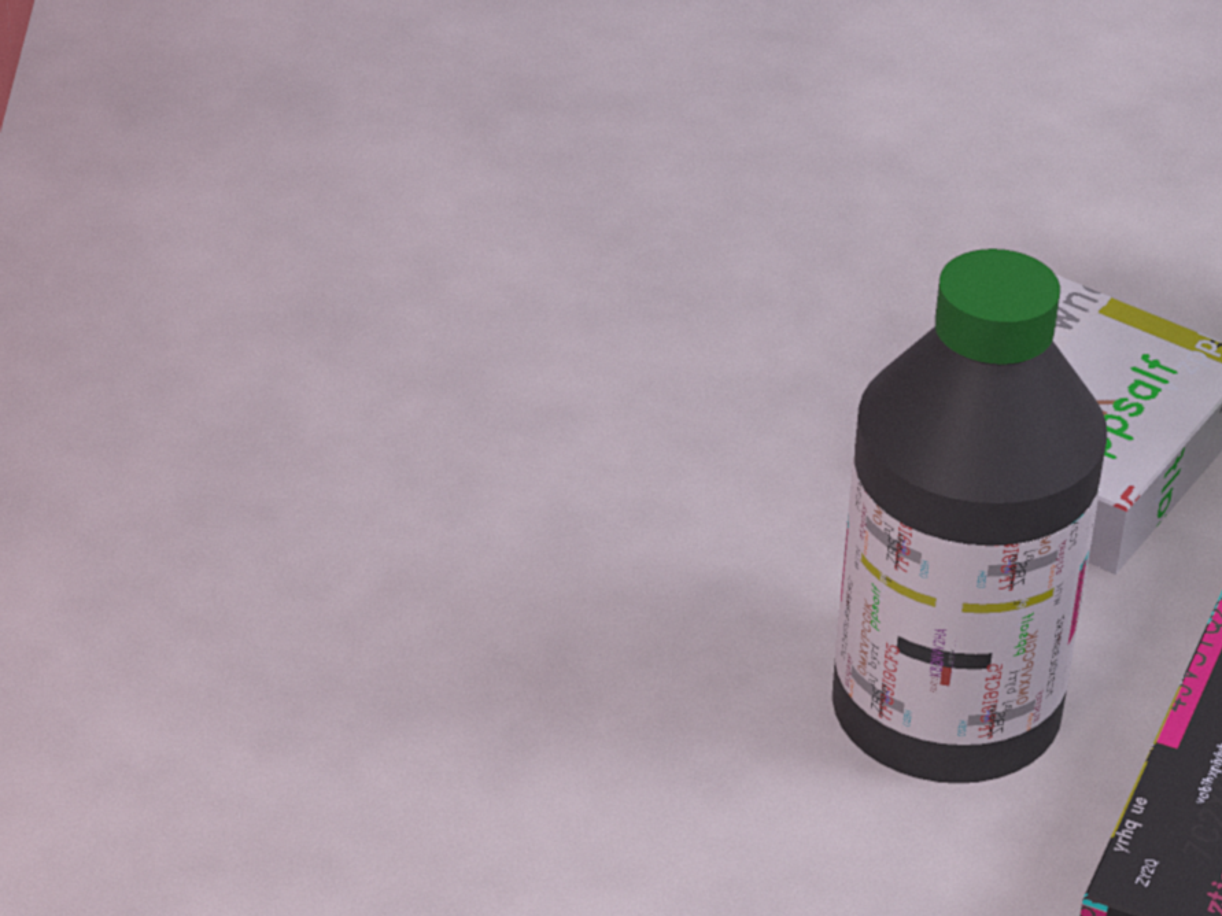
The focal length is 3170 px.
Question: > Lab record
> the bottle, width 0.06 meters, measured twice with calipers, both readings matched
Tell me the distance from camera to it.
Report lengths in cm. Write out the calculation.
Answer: Actual size ≈ 6.0 cm (given)
Endpoints: (850, 497), (1091, 534)
Size in pixels = √((1091 - 850)² + (534 - 497)²) = 244 px
Depth = focal length × actual size / size in pixels = 3170 × 6.0 / 244 = 78.0 cm
